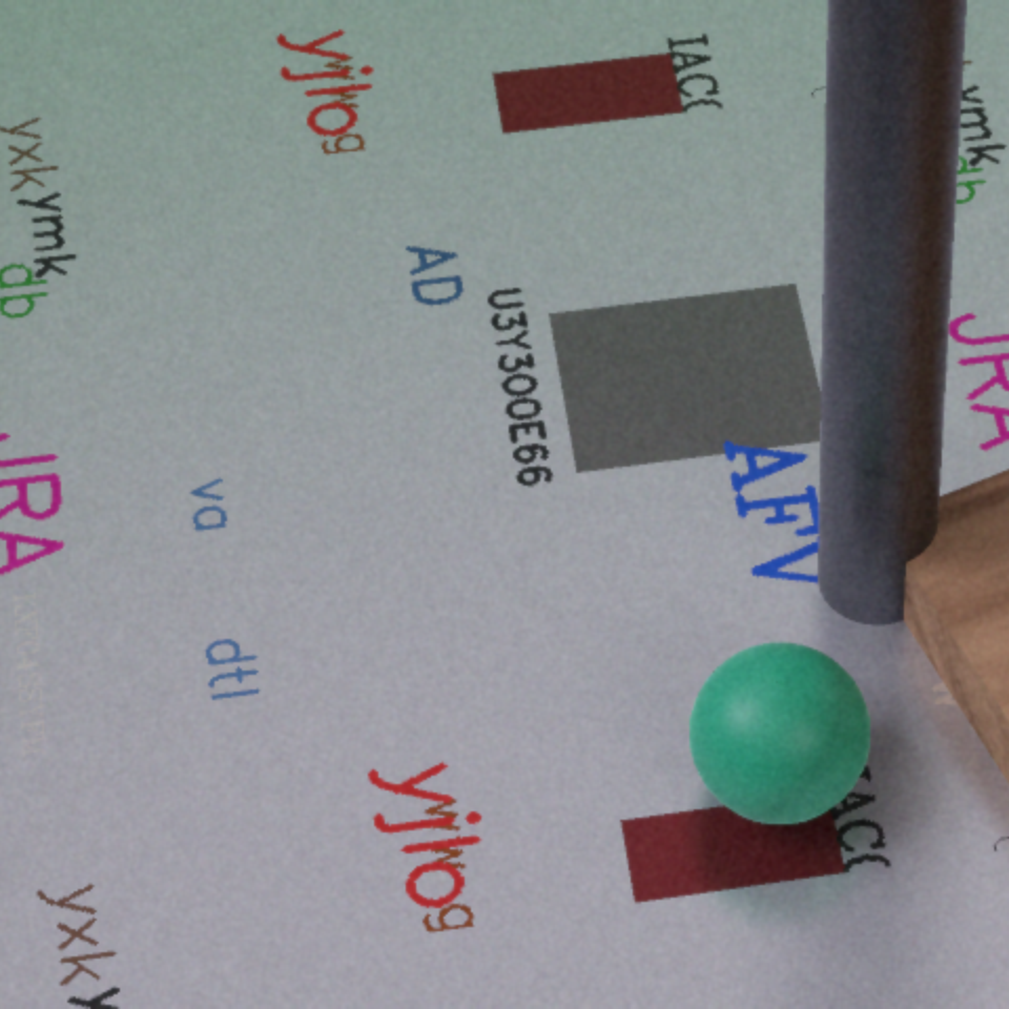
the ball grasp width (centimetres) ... 2.9
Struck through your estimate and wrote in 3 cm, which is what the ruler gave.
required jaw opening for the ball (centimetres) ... 3
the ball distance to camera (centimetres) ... 64
